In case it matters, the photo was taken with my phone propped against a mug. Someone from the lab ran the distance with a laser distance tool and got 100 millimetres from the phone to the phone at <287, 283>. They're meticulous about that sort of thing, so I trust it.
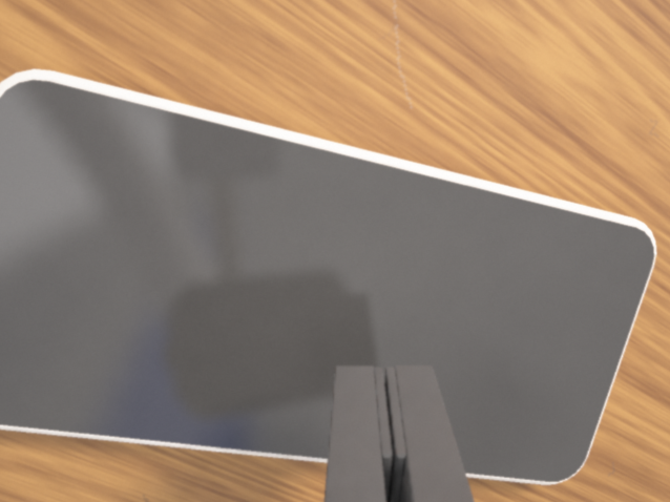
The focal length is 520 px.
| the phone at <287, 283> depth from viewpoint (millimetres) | 100 |
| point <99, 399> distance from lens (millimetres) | 98 |
